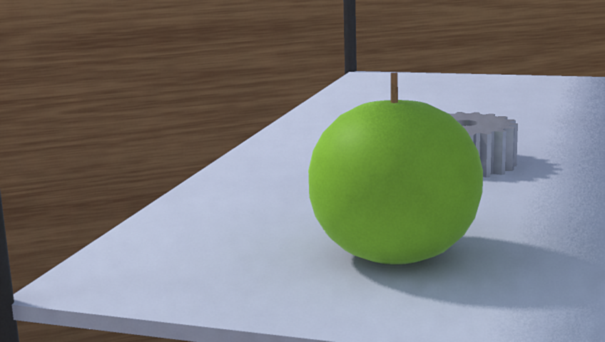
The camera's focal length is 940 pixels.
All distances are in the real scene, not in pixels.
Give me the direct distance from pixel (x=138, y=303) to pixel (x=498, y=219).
About 14.9 cm apart.
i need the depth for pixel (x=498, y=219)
About 37.3 cm.
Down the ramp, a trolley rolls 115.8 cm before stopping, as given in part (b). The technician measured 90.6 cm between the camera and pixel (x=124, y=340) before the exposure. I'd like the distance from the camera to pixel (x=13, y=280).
85.9 cm from the camera.
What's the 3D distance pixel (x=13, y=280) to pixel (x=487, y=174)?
It comes to 56.1 cm.
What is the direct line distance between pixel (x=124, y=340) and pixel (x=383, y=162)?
65.6 cm
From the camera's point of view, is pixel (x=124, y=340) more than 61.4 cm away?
Yes.
